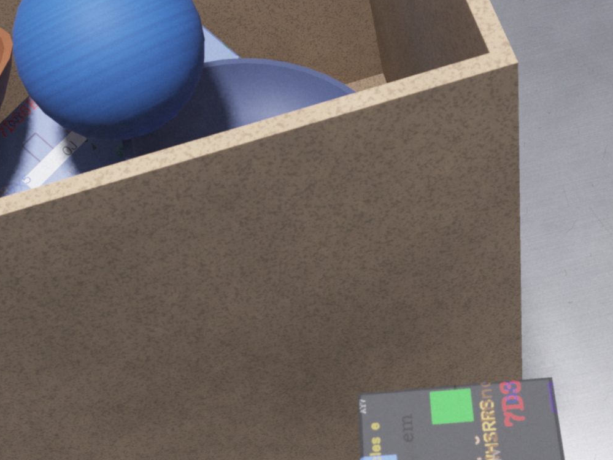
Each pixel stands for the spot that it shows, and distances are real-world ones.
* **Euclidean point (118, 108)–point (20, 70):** 3.2 cm
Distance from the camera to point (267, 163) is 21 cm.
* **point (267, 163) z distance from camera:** 21 cm
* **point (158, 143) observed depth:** 33.4 cm
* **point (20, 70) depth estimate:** 28.8 cm
